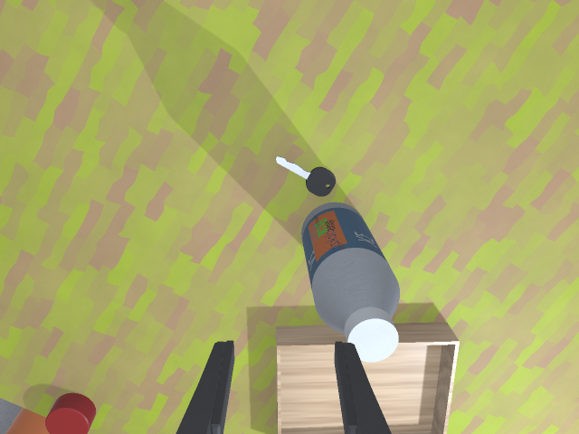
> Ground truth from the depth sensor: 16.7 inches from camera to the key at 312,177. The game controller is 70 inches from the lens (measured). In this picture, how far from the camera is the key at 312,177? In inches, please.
16.7 inches.
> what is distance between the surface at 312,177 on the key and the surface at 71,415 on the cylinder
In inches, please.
Approx. 13.1 inches.
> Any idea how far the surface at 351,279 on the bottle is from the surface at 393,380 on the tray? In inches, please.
Approx. 9.4 inches.
